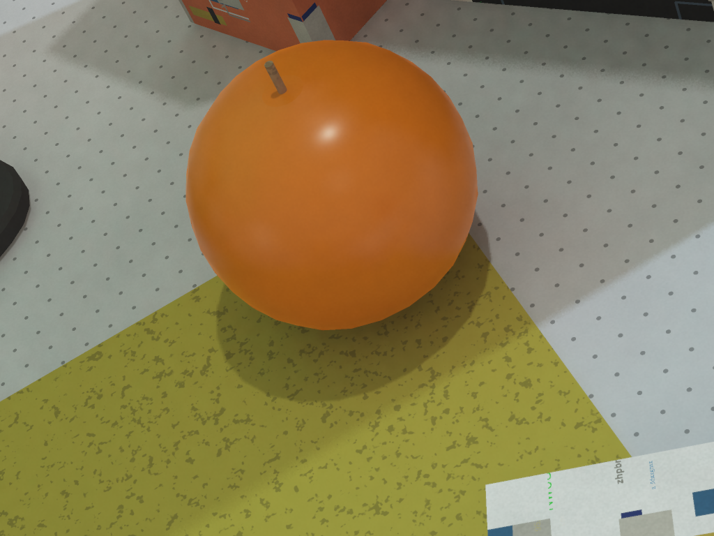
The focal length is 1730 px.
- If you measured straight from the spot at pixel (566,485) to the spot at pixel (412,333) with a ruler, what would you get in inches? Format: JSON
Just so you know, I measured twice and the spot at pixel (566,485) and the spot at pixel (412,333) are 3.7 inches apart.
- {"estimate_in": 3.7}
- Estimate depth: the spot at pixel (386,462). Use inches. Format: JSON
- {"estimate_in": 18.5}
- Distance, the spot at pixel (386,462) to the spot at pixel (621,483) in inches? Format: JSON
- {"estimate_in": 3.2}
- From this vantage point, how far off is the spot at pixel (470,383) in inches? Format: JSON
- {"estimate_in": 18.8}
